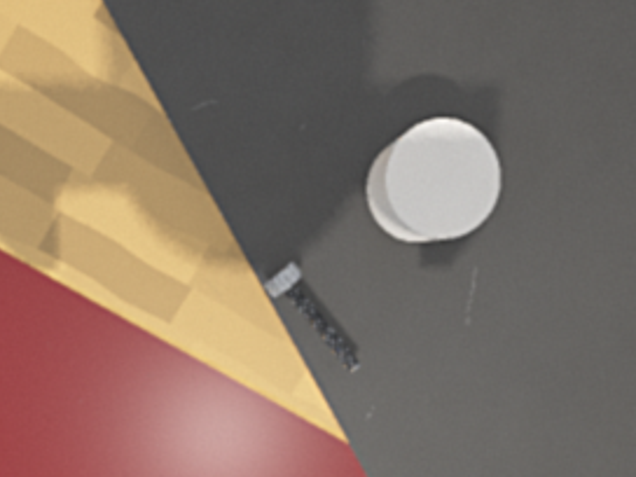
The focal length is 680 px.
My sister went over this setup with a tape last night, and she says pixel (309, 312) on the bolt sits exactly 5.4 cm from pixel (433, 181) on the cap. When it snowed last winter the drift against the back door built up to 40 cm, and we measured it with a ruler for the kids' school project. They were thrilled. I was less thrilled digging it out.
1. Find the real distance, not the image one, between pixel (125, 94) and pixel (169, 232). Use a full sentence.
The distance from pixel (125, 94) to pixel (169, 232) is 4.4 cm.
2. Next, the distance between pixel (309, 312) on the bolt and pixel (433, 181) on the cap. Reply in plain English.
Straight-line distance, pixel (309, 312) on the bolt to pixel (433, 181) on the cap: 5.4 cm.
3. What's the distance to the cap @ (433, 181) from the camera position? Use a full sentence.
The depth of the cap @ (433, 181) is 19.6 cm.
